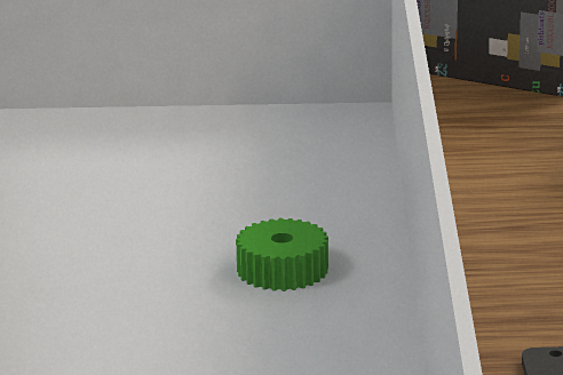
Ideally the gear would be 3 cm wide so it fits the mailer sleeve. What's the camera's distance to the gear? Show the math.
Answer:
Physical span ~ 2.9 cm
Opposite edges: (237, 254), (327, 254)
Apparent span = 327 - 237 = 90 px
Focal length ~ 1950 px
Distance = focal length * physical span / apparent span = 1950 * 2.9 / 90 = 62.8 cm
